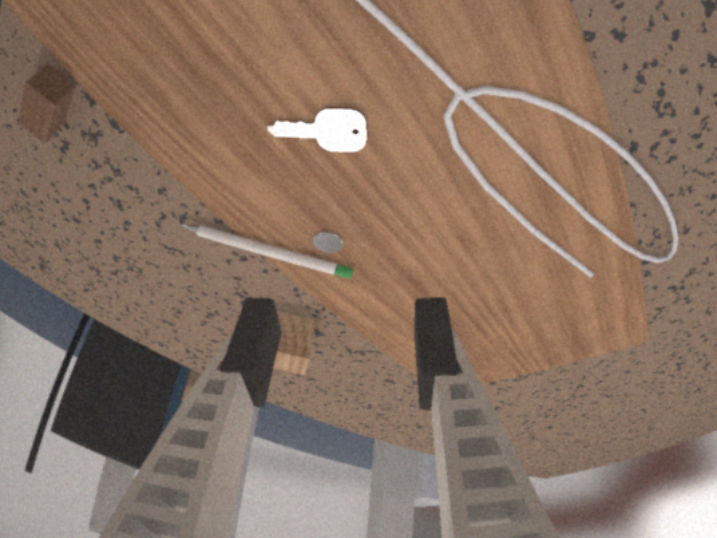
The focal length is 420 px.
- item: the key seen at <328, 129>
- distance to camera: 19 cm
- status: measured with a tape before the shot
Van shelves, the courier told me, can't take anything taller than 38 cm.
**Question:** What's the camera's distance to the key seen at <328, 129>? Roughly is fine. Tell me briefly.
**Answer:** No need to estimate: it's 19 cm.

